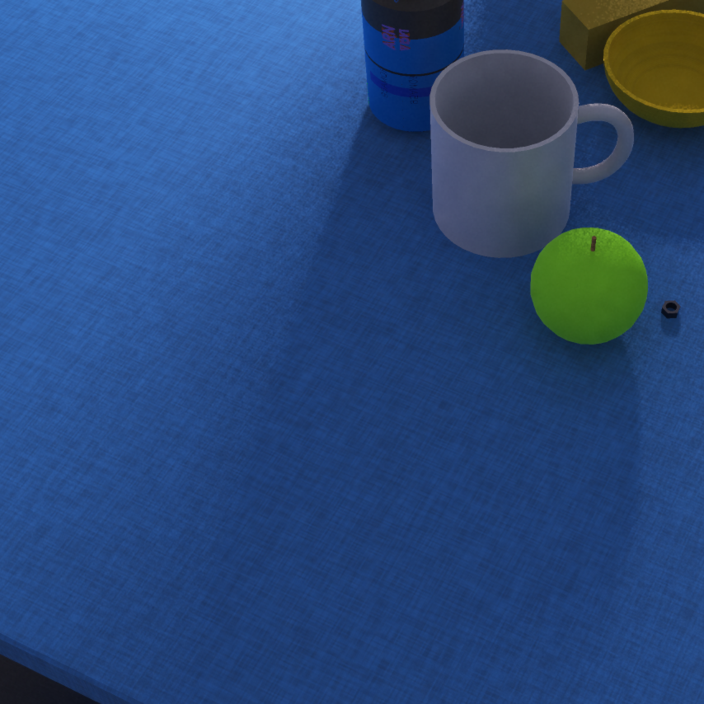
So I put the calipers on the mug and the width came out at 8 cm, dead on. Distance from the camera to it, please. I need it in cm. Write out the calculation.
Actual size = 8.0 cm (as stated)
Endpoints: (430, 102), (570, 199)
Size in pixels = sqrt((570 - 430)^2 + (199 - 102)^2) = 170 px
Focal length ≈ 1410 px
Distance = focal length * actual size / size in pixels = 1410 * 8.0 / 170 = 66.4 cm
